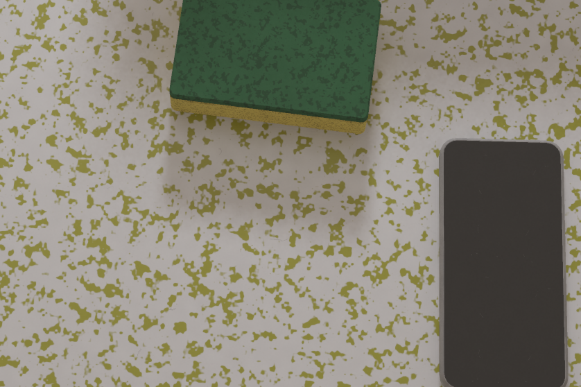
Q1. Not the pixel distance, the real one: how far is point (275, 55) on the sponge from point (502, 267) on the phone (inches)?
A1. 6.9 inches

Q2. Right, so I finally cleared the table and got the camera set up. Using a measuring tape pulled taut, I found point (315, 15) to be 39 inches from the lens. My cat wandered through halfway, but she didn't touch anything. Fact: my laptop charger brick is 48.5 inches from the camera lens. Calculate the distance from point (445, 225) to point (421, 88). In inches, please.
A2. 3.3 inches

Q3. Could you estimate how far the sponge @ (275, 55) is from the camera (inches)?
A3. 38.7 inches

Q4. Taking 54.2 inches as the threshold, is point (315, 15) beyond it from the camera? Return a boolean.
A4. False

